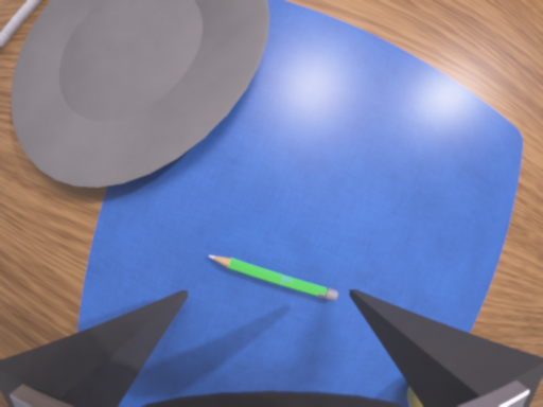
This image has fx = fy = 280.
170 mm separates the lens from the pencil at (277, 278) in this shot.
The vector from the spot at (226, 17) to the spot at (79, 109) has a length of 129 mm.
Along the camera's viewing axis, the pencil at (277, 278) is 170 mm out.
